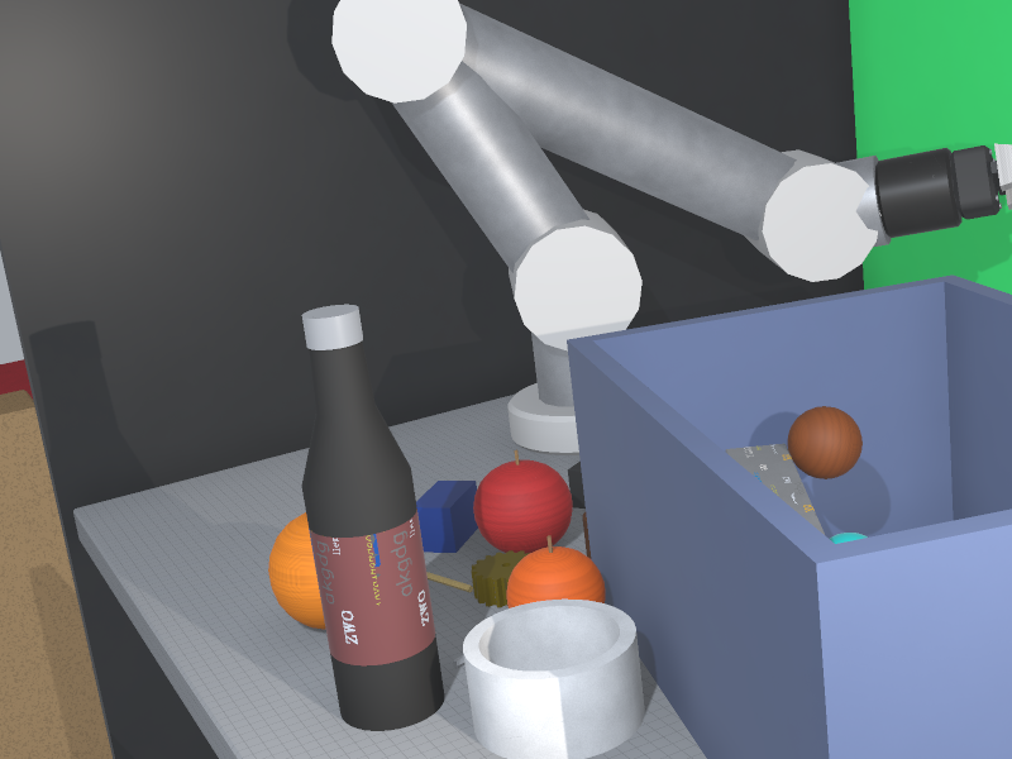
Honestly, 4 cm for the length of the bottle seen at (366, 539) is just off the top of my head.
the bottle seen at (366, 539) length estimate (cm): 24
